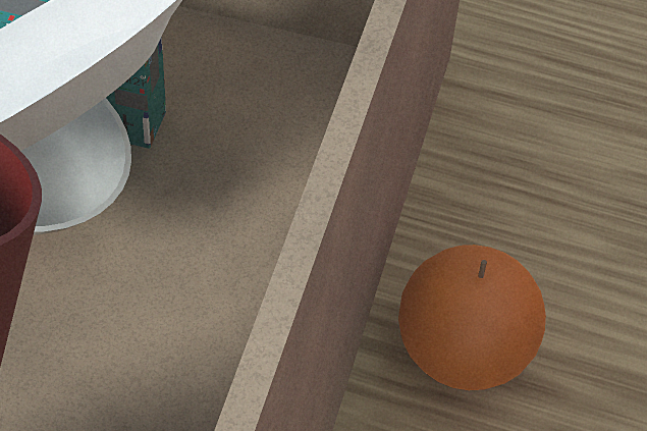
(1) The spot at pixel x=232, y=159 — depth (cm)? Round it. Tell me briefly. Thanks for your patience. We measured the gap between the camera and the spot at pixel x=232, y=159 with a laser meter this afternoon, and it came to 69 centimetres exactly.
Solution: 69 centimetres.
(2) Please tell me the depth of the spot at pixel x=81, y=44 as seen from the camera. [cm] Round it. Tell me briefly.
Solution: 60 centimetres.
